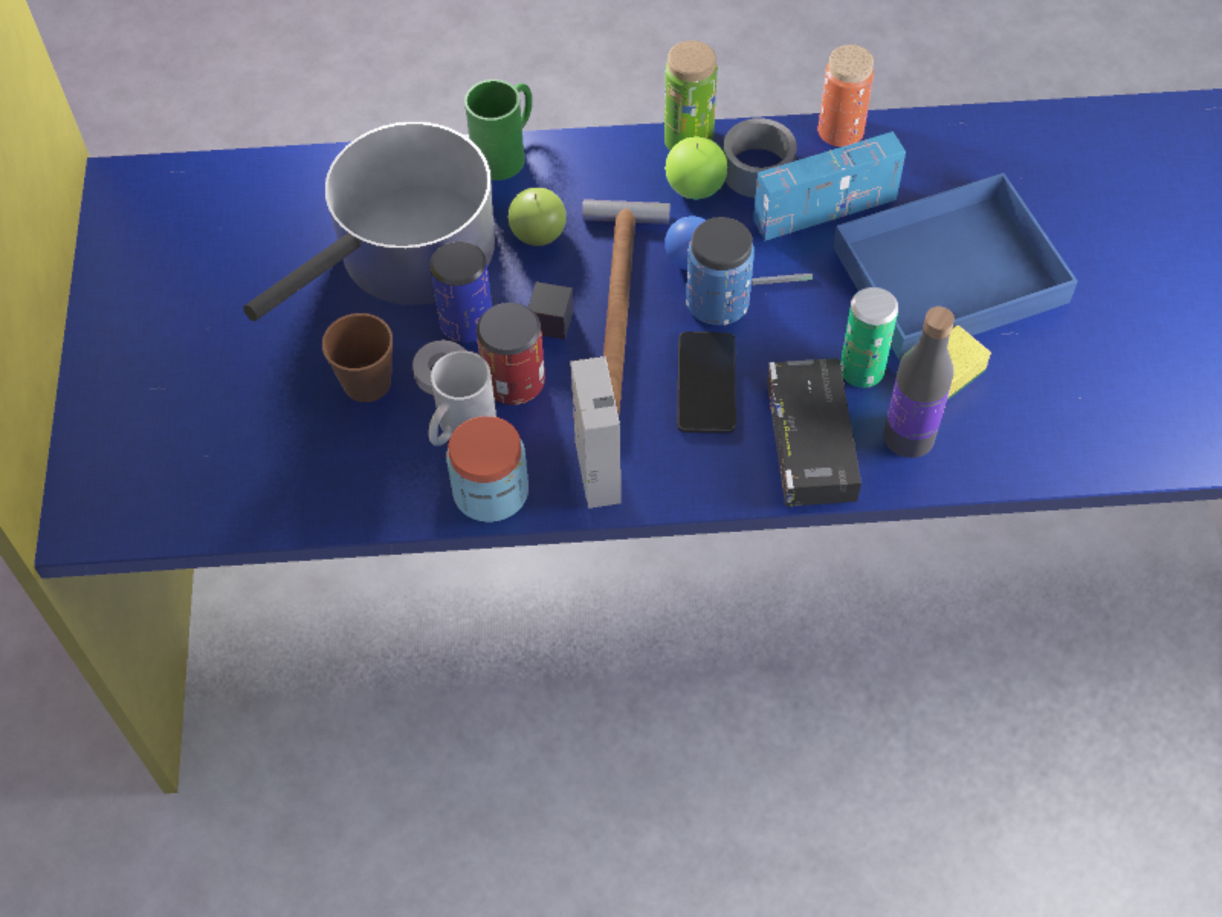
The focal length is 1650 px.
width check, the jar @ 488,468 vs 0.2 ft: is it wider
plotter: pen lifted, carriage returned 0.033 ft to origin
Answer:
Yes
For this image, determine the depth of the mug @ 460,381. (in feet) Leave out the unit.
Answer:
6.4
